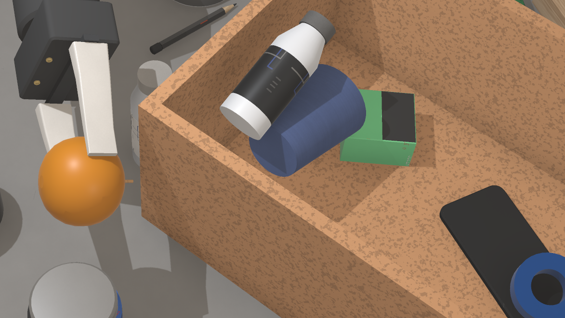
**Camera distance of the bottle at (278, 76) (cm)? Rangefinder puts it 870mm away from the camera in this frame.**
87 centimetres.

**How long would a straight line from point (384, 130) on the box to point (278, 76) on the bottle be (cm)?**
15.1 centimetres.

